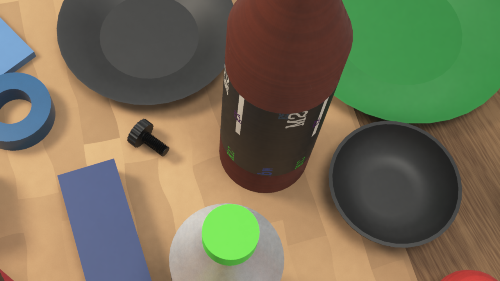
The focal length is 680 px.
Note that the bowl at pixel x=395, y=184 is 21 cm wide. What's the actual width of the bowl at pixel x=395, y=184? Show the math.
Actual size = 21.0 cm (given)
Answer: 21.0 cm
